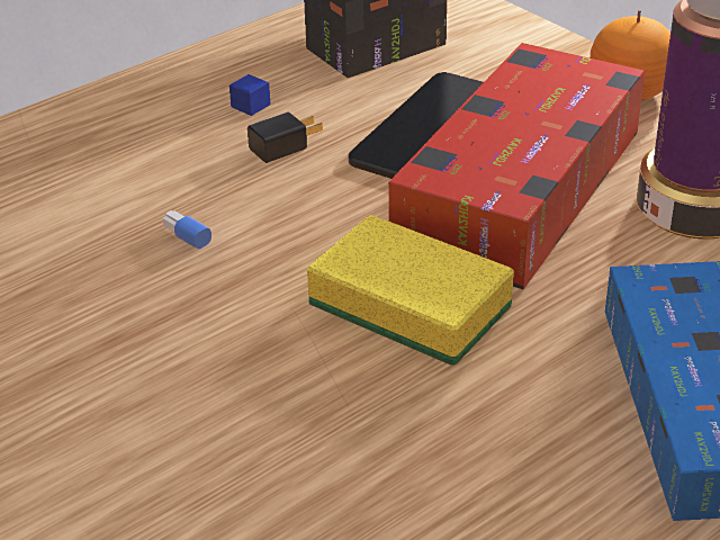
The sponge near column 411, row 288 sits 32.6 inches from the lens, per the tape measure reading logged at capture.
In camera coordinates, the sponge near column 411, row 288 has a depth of 32.6 inches.
